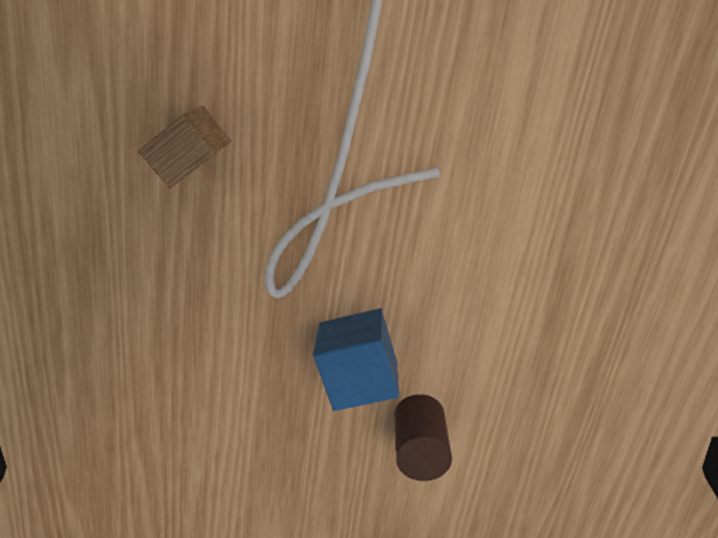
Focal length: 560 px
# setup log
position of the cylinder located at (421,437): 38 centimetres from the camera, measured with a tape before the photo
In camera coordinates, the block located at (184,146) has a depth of 31.5 centimetres.
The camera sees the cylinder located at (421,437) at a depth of 38 centimetres.
